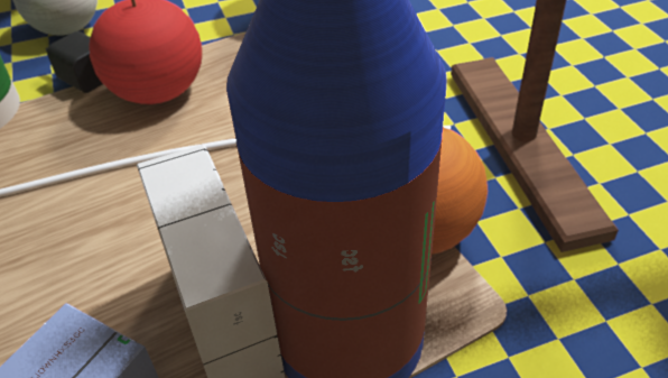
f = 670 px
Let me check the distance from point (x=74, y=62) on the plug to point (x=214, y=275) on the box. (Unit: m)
From point (x=74, y=62) on the plug to point (x=214, y=275) on the box it is 0.249 metres.
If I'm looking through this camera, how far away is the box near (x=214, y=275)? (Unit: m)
Relative to the camera, the box near (x=214, y=275) sits at a depth of 0.243 metres.
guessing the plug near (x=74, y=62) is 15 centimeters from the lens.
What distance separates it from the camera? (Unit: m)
Relative to the camera, the plug near (x=74, y=62) sits at a depth of 0.429 metres.
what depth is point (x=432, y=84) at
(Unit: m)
The z-distance from the camera to point (x=432, y=84) is 0.19 metres.
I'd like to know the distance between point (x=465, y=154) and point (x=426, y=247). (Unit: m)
From point (x=465, y=154) to point (x=426, y=247) it is 0.085 metres.
